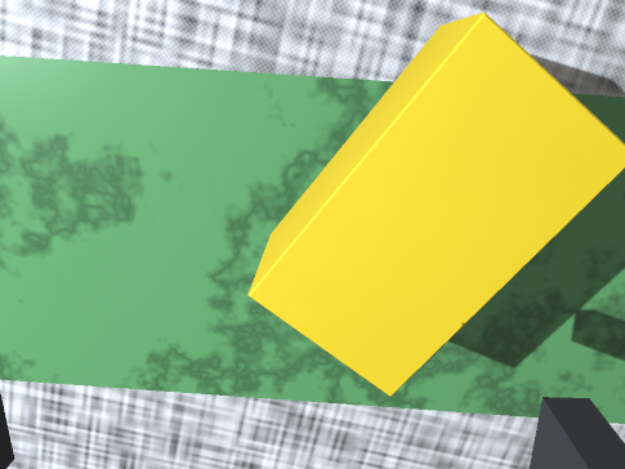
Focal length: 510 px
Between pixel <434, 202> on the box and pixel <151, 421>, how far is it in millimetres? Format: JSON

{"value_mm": 257}

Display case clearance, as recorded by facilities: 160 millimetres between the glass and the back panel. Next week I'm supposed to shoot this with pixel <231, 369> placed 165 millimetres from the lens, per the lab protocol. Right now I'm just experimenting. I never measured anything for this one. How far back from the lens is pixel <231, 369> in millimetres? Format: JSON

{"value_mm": 332}

